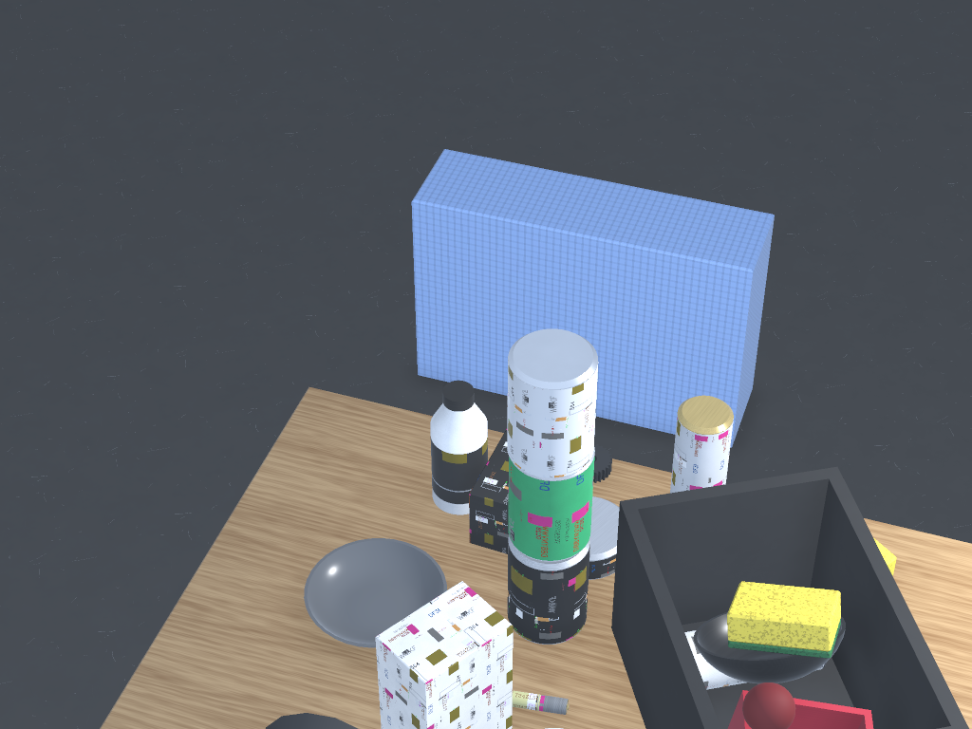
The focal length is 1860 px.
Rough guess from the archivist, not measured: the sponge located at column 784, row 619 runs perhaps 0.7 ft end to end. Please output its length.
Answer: around 0.3 ft
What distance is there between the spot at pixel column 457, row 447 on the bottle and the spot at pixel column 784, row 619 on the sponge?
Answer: around 1.3 ft
